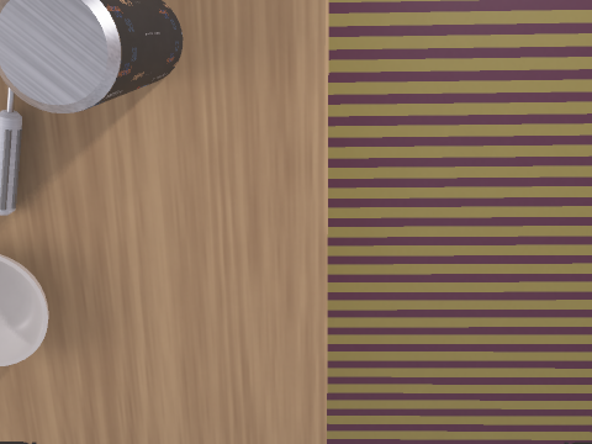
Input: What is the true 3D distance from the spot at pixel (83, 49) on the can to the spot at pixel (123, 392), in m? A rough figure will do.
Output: Approx. 0.29 metres
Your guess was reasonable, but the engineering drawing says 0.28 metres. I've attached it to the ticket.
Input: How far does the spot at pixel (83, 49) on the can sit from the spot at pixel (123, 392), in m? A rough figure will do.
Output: 0.28 metres
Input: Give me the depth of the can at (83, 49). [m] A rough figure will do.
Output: Approx. 0.23 metres
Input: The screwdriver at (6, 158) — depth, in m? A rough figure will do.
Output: Approx. 0.37 metres
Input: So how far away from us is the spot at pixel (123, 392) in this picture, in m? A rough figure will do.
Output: Approx. 0.44 metres
